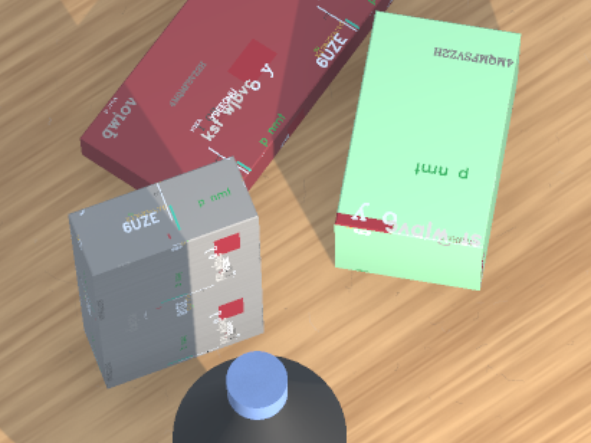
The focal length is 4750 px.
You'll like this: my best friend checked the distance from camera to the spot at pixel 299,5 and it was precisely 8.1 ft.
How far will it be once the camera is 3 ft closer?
5.1 ft

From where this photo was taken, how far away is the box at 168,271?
roughly 7.5 ft

